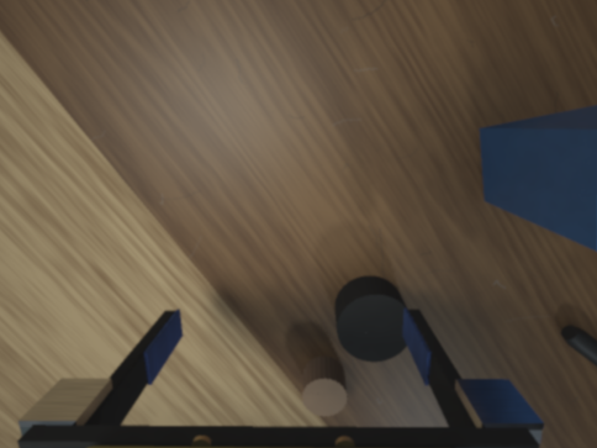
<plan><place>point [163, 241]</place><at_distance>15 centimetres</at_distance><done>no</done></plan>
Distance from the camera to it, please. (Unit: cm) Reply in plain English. Depth: 19.1 centimetres.
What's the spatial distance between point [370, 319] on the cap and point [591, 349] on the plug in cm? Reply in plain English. It comes to 11.7 centimetres.
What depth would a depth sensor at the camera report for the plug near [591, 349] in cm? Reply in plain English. Roughly 18.1 centimetres from the viewpoint.
